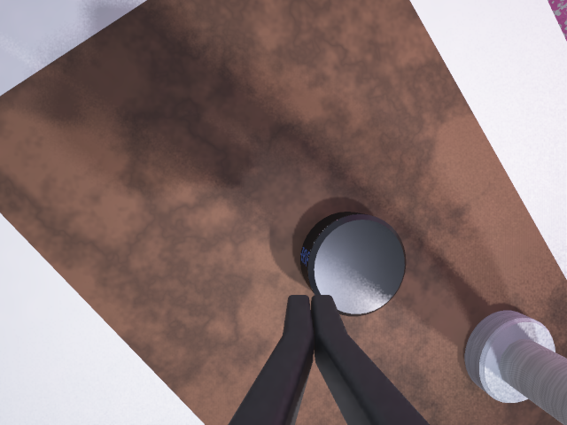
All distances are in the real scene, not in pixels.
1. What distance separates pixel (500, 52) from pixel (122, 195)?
36.9 cm
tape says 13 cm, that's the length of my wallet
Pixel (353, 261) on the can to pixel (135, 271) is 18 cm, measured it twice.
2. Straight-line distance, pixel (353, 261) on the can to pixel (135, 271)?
18 cm
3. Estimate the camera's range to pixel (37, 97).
20.2 cm
